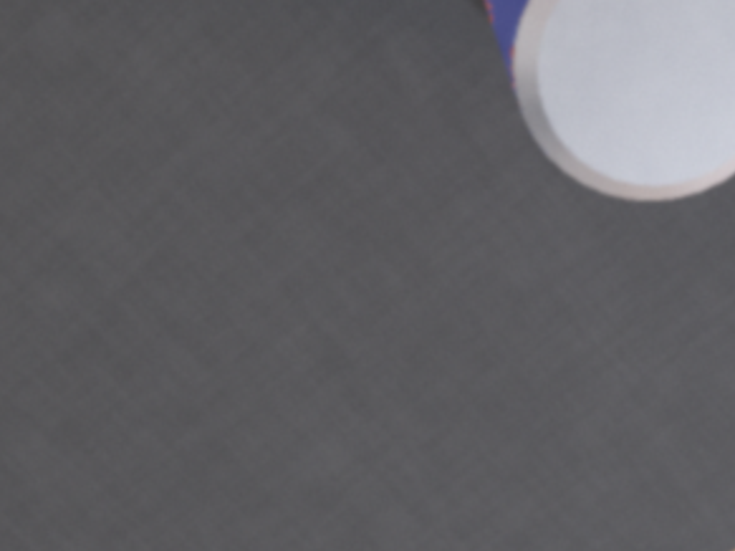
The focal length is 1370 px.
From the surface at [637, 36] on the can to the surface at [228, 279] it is 190 millimetres.
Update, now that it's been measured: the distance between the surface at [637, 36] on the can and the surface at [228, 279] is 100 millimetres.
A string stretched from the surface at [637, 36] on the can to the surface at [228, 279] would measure 100 millimetres.
